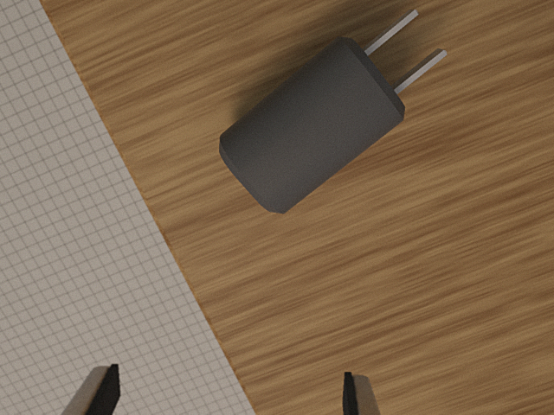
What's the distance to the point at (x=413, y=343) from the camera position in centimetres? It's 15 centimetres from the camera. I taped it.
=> The depth is 15 cm.
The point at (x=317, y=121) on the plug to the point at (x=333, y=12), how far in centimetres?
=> Straight line: 2.6 cm.
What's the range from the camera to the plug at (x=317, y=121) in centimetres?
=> It's 11.5 cm away.
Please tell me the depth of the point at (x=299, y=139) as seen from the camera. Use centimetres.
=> That's 11.6 cm.
